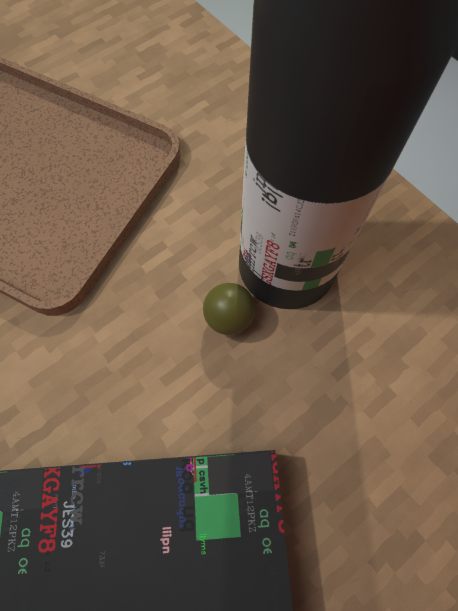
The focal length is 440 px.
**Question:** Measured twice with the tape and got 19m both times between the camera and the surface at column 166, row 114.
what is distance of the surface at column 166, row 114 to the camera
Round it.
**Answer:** About 0.47m, going by the photo. Is 19m a typo?

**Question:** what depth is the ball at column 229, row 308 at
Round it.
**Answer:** ~0.34m.

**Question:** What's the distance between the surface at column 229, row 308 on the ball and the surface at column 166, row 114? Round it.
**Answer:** ~0.25m.

